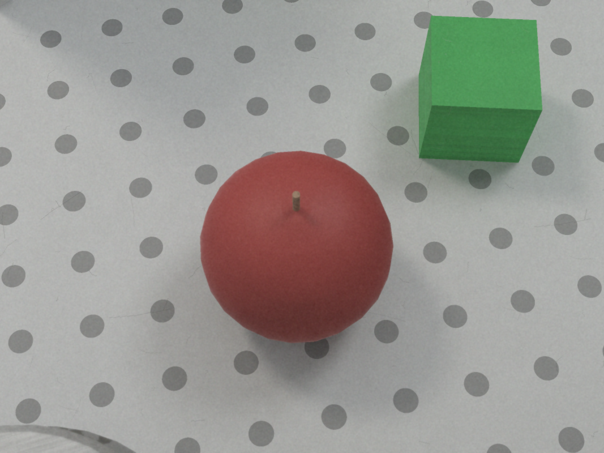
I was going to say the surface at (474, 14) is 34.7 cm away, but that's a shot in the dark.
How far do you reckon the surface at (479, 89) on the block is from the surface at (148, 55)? Approx. 14.9 cm
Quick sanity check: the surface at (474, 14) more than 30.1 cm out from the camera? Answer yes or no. Yes
